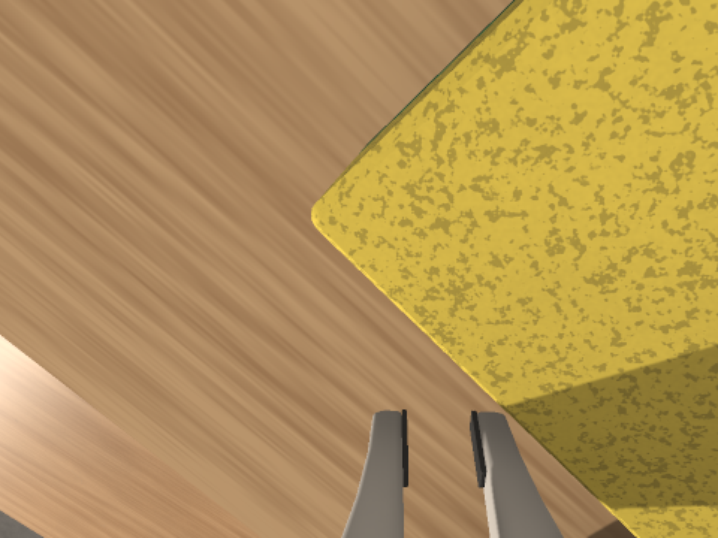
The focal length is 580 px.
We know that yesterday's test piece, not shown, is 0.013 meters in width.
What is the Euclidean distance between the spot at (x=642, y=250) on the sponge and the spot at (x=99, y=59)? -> I'd say 0.102 meters.
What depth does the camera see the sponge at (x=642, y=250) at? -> It's 0.069 meters away.
